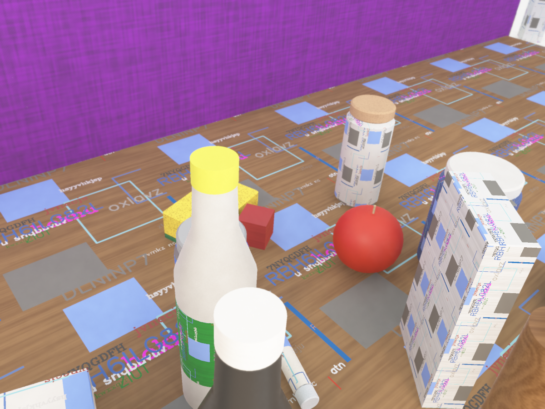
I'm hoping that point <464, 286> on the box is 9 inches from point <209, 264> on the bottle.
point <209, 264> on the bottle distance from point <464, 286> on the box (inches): 7
